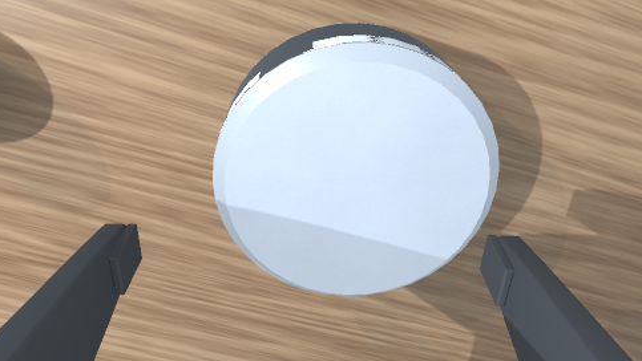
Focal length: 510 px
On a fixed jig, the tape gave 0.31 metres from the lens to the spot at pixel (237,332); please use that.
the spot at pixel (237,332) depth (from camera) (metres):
0.31
